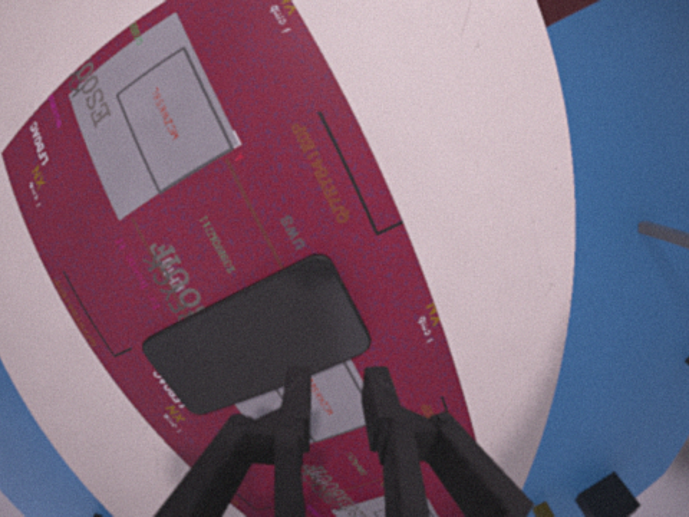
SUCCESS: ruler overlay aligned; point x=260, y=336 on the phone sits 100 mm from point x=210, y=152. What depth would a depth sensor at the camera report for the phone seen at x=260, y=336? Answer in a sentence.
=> The camera is separated from the phone seen at x=260, y=336 by 165 mm.
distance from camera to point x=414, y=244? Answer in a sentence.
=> The camera is separated from point x=414, y=244 by 166 mm.
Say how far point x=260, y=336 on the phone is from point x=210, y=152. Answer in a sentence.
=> A string stretched from point x=260, y=336 on the phone to point x=210, y=152 would measure 100 mm.
